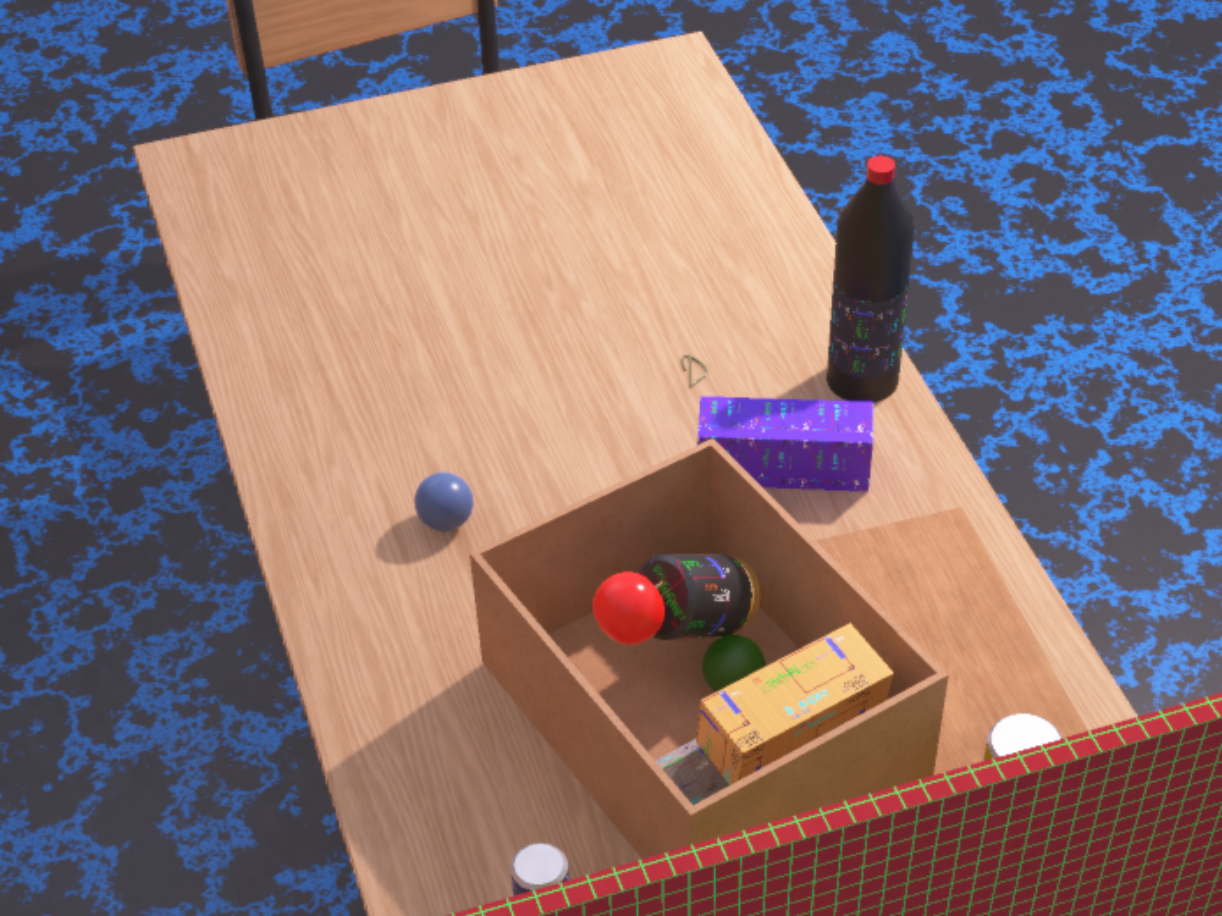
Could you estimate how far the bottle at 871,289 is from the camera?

Maybe 2.35 m.

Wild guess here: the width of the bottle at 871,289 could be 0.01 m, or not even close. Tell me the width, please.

About 0.08 m across.

